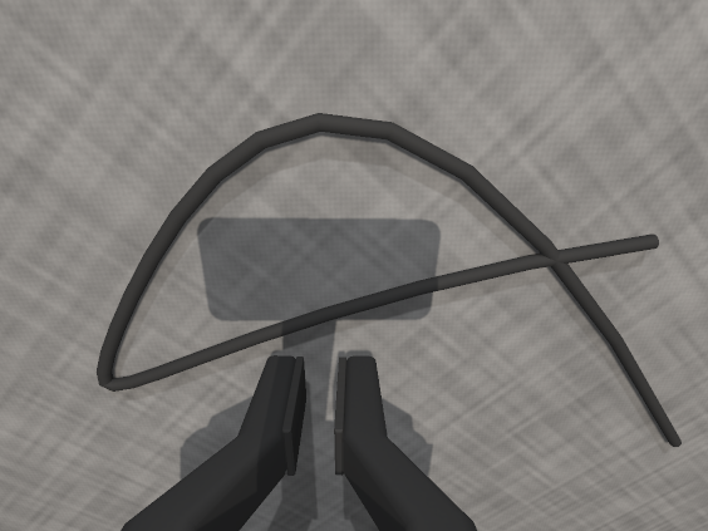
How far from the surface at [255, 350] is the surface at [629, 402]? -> about 0.129 m
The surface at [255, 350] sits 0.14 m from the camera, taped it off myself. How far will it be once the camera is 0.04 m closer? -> 0.1 m
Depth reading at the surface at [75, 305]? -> about 0.131 m
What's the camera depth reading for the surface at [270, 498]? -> about 0.177 m
